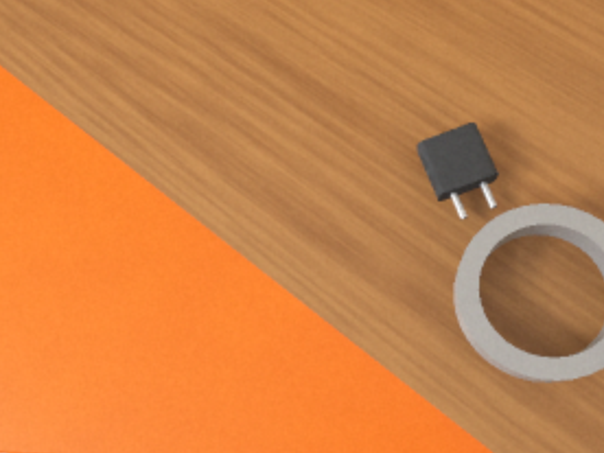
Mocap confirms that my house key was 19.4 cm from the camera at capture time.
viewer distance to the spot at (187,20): 50.1 cm
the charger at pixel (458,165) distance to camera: 42.7 cm
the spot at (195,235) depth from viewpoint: 45.7 cm
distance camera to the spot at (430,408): 40.9 cm
